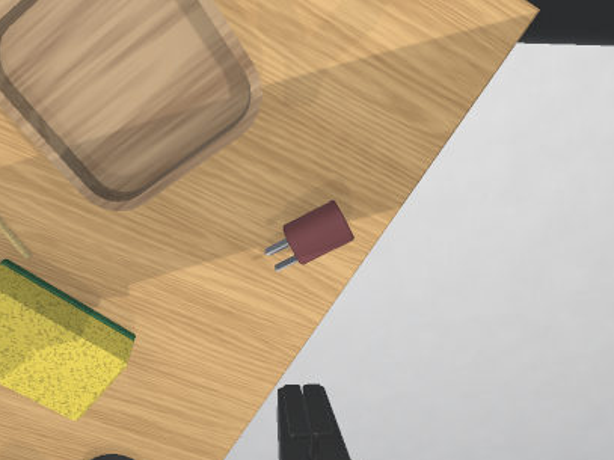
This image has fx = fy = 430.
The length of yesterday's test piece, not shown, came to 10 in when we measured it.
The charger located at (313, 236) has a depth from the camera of 10 in.
